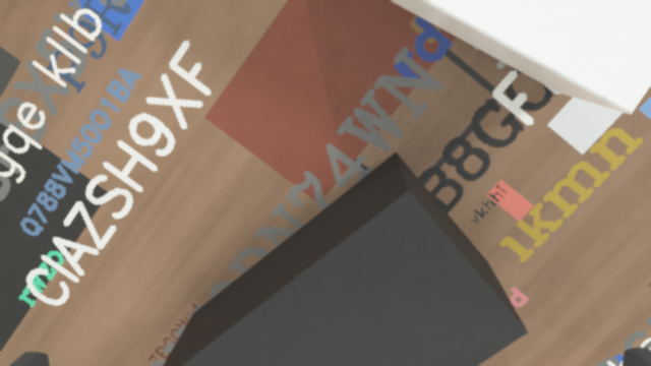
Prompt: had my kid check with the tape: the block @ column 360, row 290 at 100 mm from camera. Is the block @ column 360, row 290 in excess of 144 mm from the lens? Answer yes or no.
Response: No

